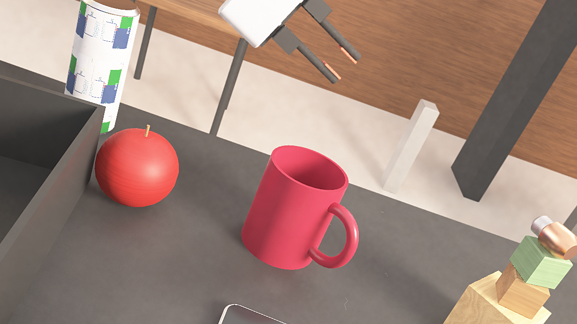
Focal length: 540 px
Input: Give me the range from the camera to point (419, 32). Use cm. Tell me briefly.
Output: Somewhere near 282.4 cm.
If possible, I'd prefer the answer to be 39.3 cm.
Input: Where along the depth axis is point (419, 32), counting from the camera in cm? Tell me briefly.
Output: Point (419, 32) sits about 282.4 cm away.
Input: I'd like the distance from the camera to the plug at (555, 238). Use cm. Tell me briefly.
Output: I'd estimate 40.9 cm.
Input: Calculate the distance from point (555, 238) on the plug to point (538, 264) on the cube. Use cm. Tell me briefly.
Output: Somewhere around 2.4 cm.
